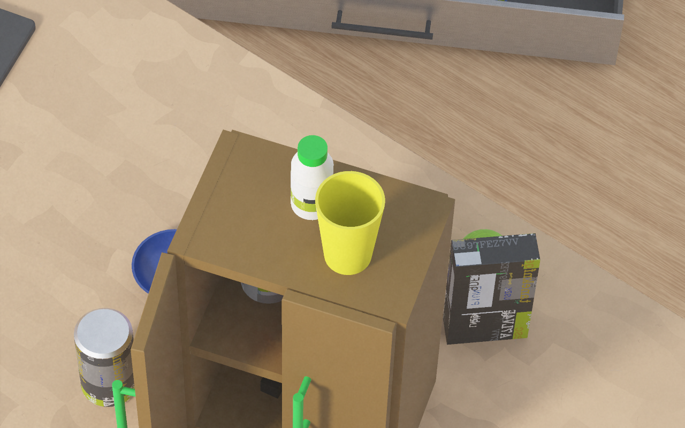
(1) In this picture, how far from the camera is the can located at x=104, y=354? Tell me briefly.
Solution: It's about 2.73 m away.
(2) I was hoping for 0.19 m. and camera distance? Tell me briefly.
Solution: I'd estimate 2.73 m.
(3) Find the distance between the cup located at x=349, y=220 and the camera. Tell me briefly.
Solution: It's 2.48 m away.
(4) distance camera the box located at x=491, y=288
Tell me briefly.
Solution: I'd say 2.78 m.
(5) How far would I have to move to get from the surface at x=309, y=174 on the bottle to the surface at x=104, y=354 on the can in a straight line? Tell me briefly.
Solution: Roughly 0.41 m in a straight line.
